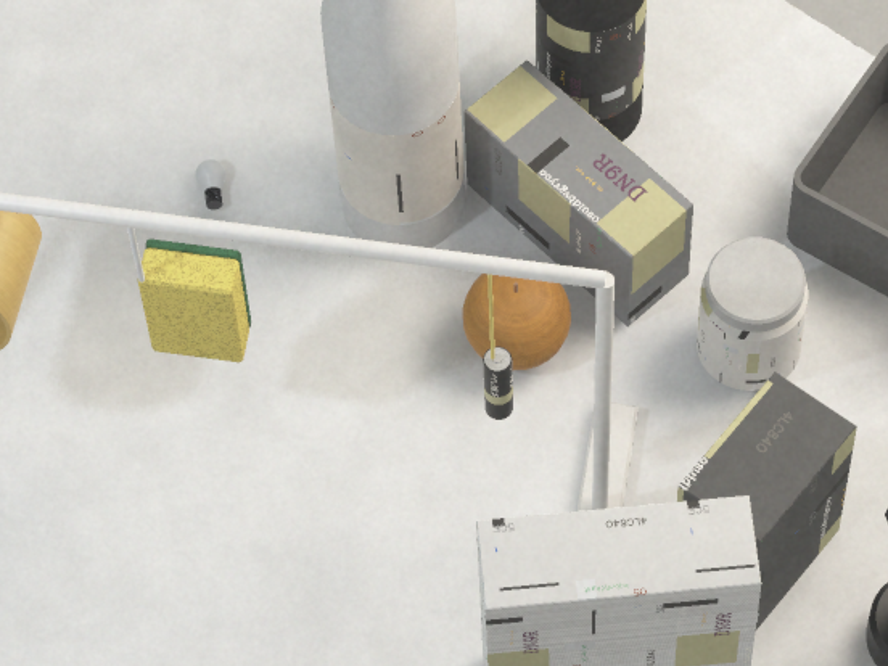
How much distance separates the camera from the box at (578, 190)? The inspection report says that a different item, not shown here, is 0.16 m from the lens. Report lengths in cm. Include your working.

Actual size: about 18.8 cm
Edge pixels: (476, 102), (680, 282)
Apparent size = sqrt((680 - 476)^2 + (282 - 102)^2) = 272 px
Focal length: about 3390 px
Distance from the camera = focal length * actual size / apparent size = 3390 * 18.8 / 272 = 234.3 cm
